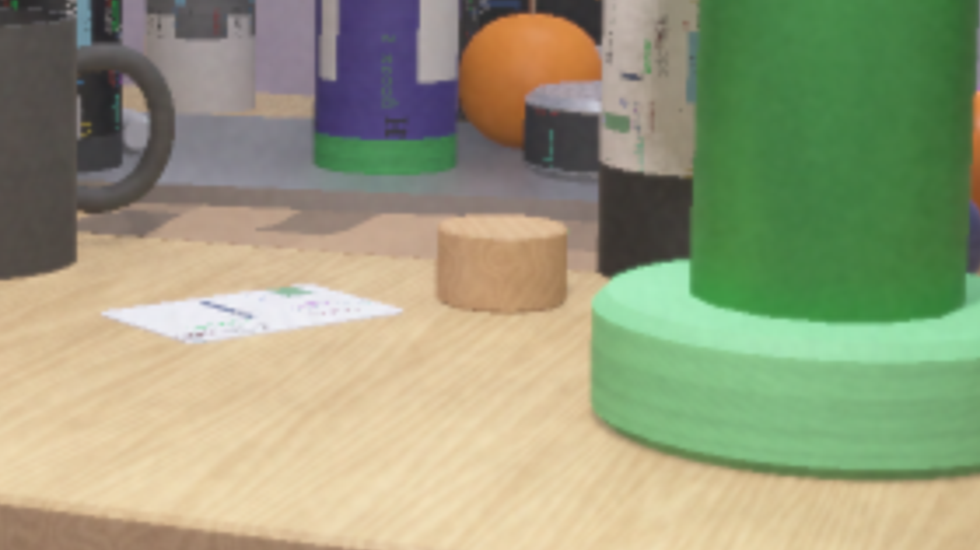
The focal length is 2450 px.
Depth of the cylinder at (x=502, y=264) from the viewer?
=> Approximately 800 millimetres.
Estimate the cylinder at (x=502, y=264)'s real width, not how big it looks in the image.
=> I'd put it at 41 millimetres.
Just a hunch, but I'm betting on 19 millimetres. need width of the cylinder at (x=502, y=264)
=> I'd say 41 millimetres.
